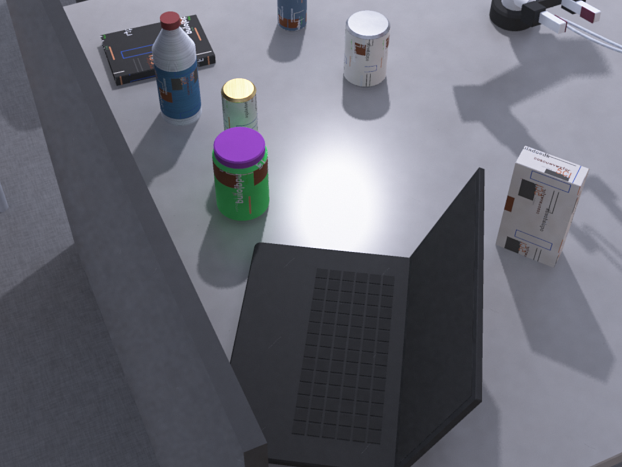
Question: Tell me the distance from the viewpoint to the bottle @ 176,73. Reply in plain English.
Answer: 1.49 m, roughly.

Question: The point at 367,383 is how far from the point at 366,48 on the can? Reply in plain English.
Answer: Looks like 0.59 m.

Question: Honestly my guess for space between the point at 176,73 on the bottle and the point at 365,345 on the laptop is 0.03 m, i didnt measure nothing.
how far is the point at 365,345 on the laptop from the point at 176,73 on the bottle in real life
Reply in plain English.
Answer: Roughly 0.53 m in a straight line.

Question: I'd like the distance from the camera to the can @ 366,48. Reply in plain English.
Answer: Depth: 1.57 m.

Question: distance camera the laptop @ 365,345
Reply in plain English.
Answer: Around 1.28 m.

